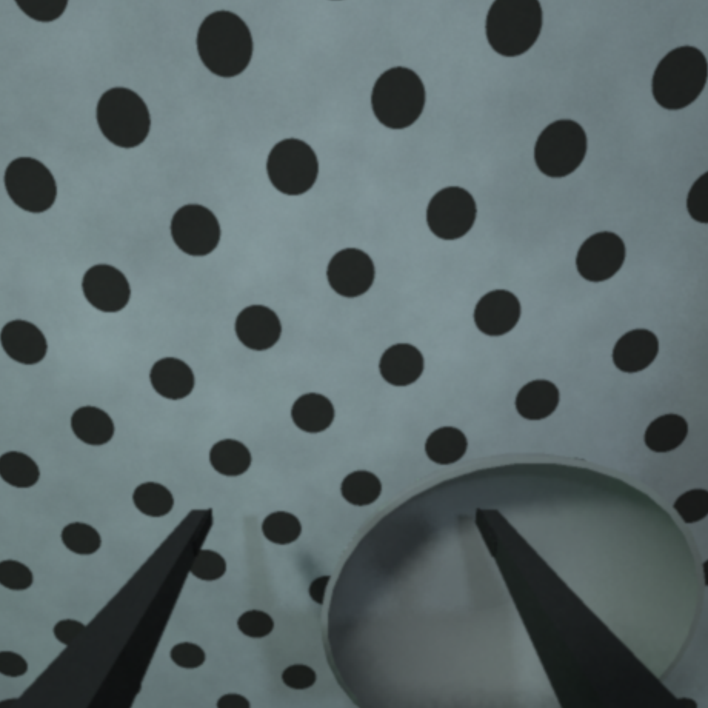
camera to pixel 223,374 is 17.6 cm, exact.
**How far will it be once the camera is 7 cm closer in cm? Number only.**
10.6

